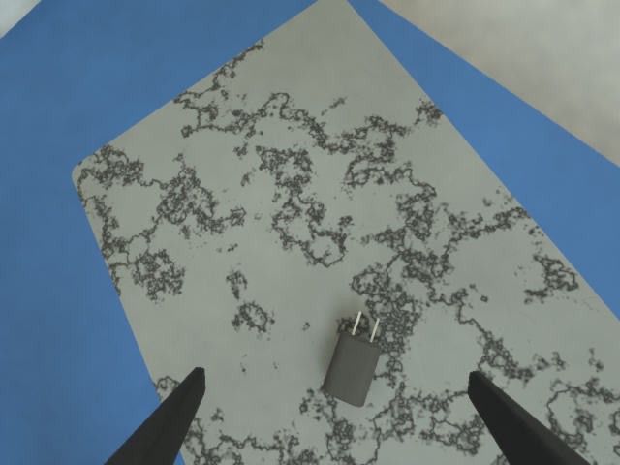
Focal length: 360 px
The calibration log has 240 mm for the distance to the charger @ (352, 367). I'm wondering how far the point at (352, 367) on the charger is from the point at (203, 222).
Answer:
173 mm
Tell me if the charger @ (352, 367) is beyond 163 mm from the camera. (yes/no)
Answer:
yes
